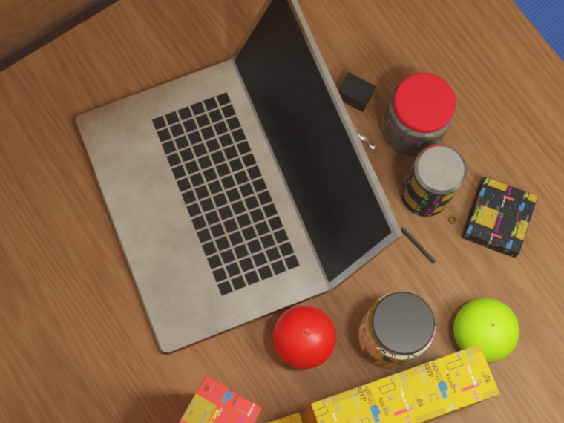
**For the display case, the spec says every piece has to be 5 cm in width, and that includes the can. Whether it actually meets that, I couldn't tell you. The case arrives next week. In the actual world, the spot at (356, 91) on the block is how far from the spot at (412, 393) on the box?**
About 44 cm.

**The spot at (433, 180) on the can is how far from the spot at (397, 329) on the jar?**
About 19 cm.

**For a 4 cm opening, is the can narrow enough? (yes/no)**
No.

